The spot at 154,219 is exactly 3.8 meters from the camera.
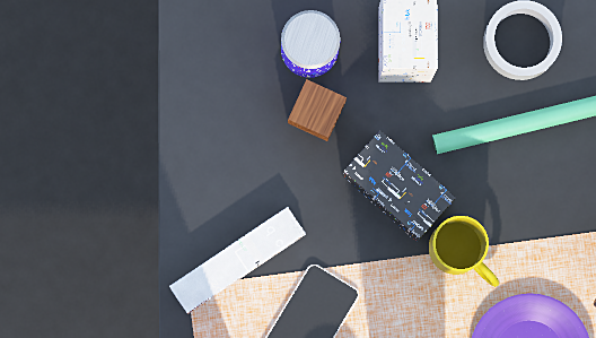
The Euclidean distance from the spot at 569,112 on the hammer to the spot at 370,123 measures 0.2 meters.
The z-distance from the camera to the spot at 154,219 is 3.8 meters.
